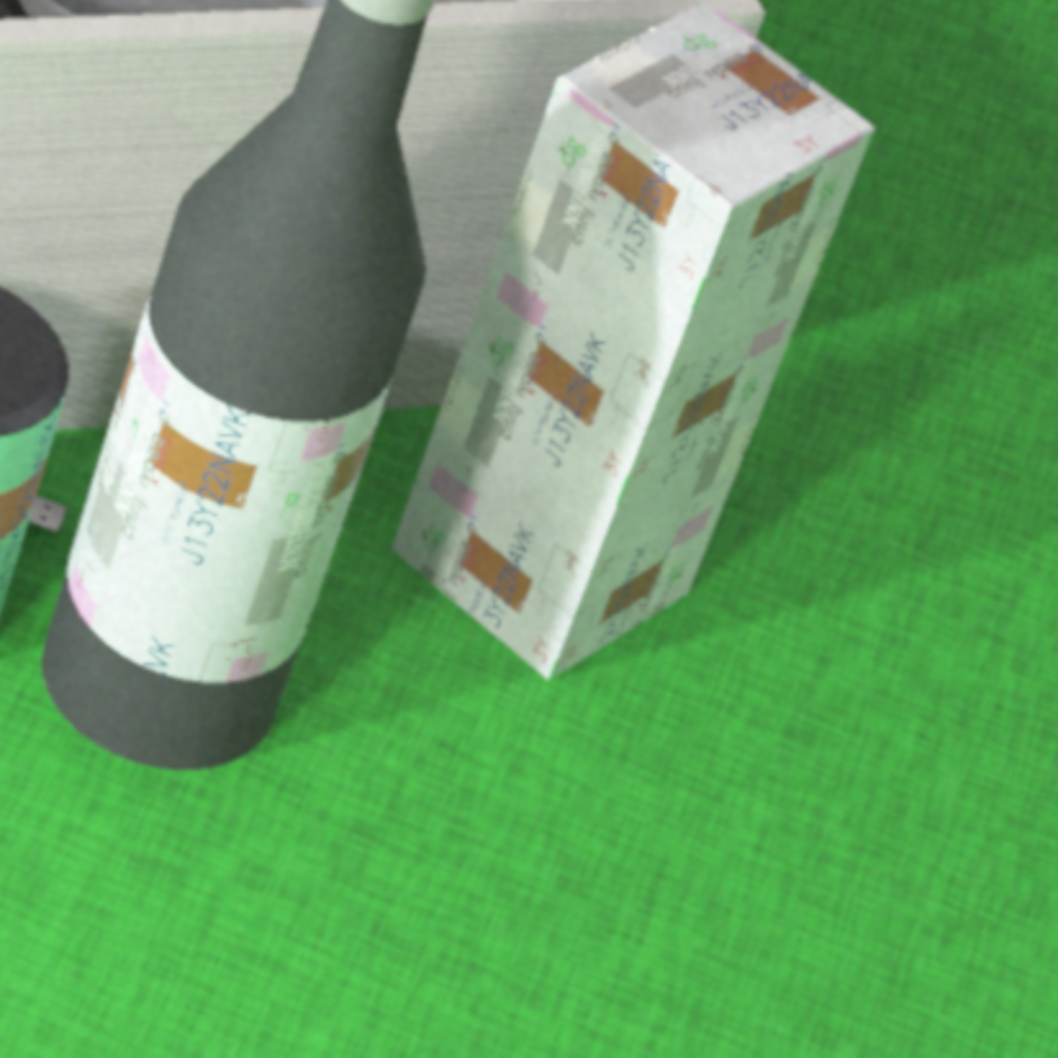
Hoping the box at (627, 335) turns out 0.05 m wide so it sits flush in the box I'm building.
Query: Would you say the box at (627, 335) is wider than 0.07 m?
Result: yep
